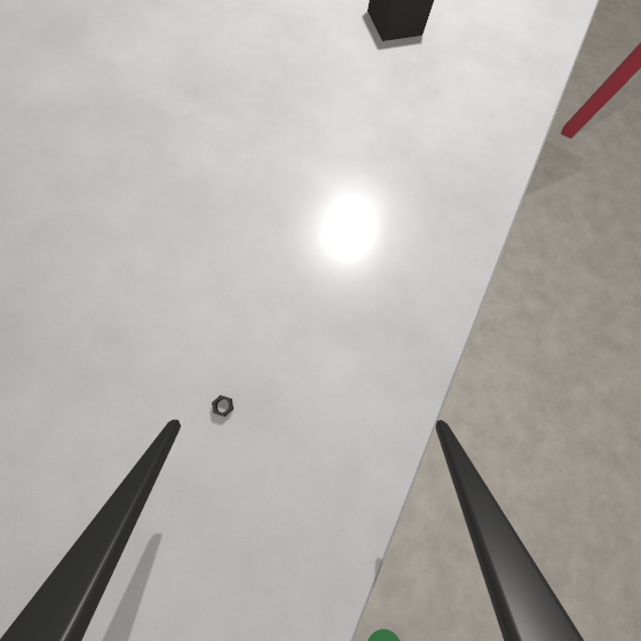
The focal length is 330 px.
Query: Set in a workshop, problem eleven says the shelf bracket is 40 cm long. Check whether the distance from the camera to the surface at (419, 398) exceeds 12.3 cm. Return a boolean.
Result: true
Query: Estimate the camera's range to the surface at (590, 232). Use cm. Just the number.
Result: 118.6
